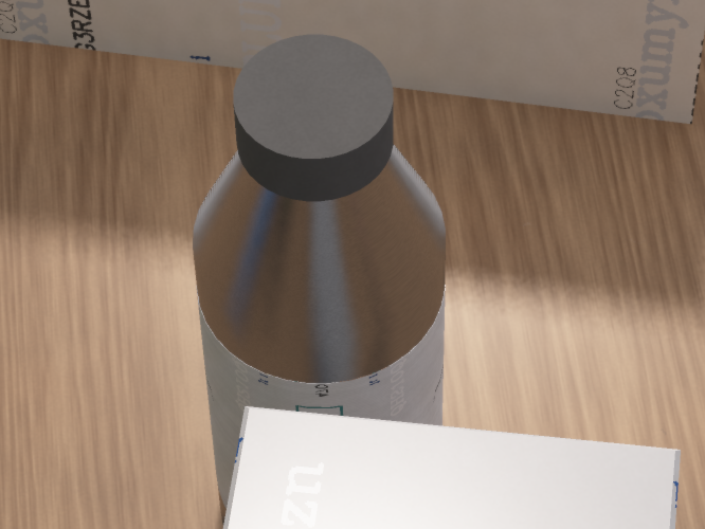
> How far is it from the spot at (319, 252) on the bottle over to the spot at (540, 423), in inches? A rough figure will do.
5 in
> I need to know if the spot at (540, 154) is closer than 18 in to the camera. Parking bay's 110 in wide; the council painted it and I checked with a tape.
No
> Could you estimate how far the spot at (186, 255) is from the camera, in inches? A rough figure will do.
27 in
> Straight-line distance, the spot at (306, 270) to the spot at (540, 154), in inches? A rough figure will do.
7 in
